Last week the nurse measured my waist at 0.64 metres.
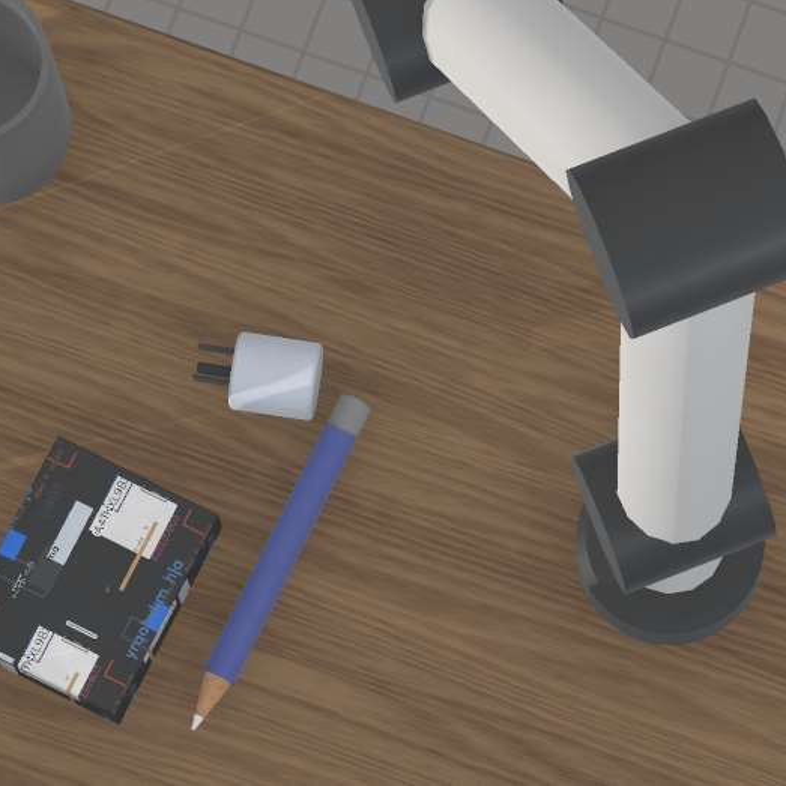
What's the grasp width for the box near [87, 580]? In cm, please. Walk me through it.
Depth ≈ 249.4 cm
Endpoints: (5, 536), (172, 623)
Apparent size = √((172 − 5)² + (623 − 536)²) = 188 px
Focal length ≈ 6380 px
Real size = depth × apparent size / focal length = 249.4 × 188 / 6380 = 7.3 cm
